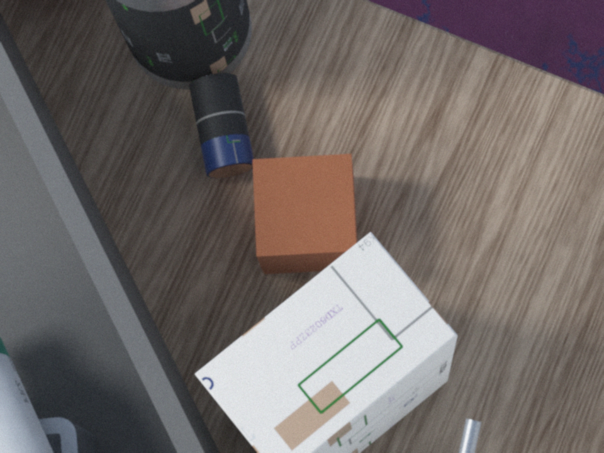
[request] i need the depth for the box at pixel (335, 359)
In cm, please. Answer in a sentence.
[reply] Along the camera's viewing axis, the box at pixel (335, 359) is 76.1 centimetres out.
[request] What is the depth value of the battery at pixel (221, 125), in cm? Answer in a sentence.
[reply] The camera is separated from the battery at pixel (221, 125) by 92.7 centimetres.
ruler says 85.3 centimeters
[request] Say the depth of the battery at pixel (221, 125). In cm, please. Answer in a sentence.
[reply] The z-distance from the camera to the battery at pixel (221, 125) is 85.3 centimetres.
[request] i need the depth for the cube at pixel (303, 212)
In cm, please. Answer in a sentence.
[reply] Measured from the camera, the cube at pixel (303, 212) is 82 centimetres away.
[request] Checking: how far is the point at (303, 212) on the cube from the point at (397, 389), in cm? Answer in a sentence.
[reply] Measured in 3D, the distance from the point at (303, 212) on the cube to the point at (397, 389) is 13.2 centimetres.
